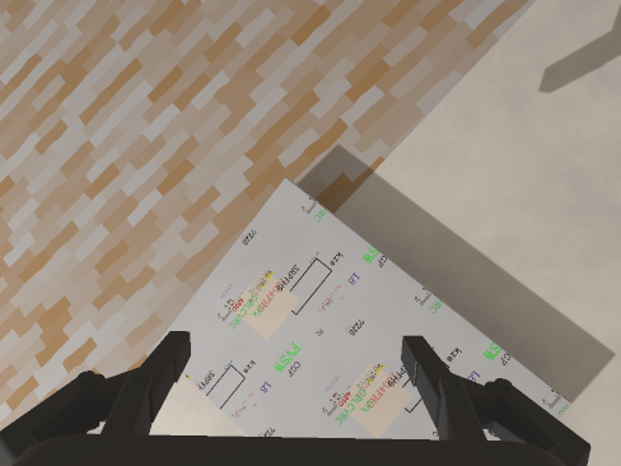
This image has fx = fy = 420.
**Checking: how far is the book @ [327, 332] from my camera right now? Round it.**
27 centimetres

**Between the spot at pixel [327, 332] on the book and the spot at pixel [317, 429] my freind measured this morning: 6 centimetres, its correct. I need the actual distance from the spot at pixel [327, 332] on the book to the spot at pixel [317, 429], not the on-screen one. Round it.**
6 centimetres

